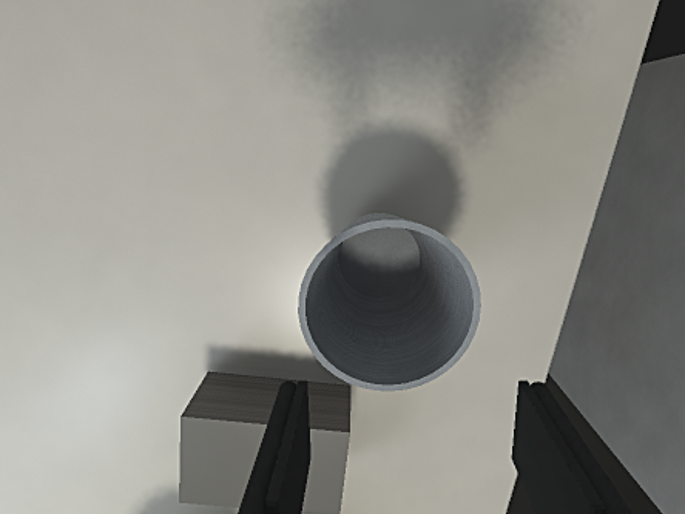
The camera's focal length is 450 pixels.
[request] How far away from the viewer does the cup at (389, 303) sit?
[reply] 10.1 inches
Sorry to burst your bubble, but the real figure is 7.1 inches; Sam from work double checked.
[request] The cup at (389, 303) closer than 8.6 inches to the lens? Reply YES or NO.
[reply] YES
